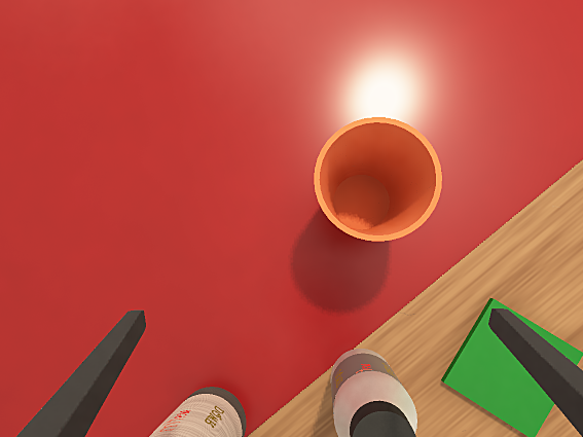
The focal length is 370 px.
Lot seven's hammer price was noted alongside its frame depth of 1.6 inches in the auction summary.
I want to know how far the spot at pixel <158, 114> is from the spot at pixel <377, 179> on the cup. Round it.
About 7 inches.
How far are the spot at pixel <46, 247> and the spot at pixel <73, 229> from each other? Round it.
I get 1 inch.
